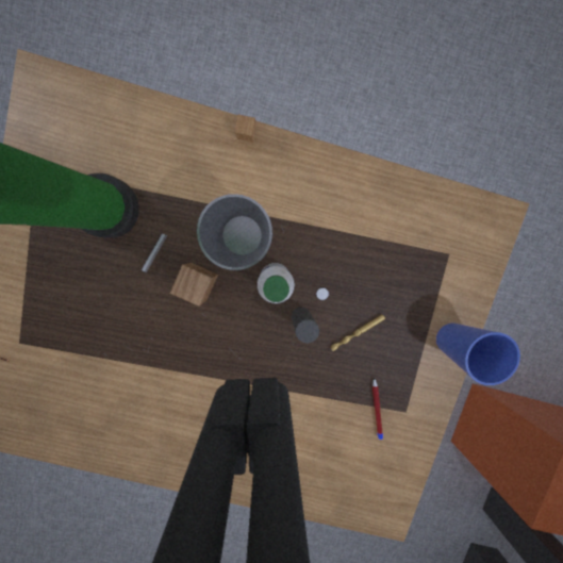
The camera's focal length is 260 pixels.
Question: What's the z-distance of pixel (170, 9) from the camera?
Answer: 42.4 inches

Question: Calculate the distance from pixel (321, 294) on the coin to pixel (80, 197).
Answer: 12.9 inches

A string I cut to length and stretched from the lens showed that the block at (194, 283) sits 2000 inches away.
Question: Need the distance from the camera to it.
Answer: It looks closer to 14.1 inches, so I'd double-check that 2000 inches.

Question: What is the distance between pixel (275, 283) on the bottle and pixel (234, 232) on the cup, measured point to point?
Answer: 5.4 inches

